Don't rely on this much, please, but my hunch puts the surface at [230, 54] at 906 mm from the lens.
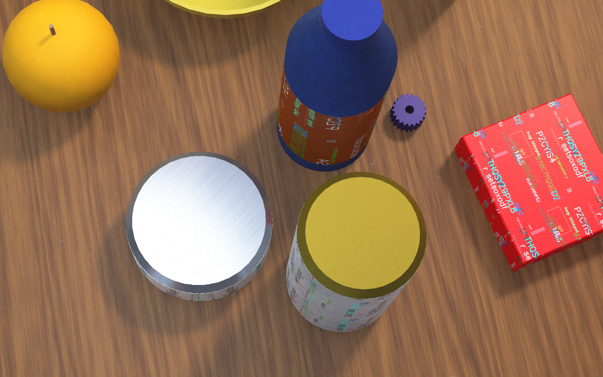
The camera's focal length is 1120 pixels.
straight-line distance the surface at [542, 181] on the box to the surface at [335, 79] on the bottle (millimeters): 176
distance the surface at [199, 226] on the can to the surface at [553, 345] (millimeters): 226
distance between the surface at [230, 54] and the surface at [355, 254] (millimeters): 209
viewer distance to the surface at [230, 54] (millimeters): 714
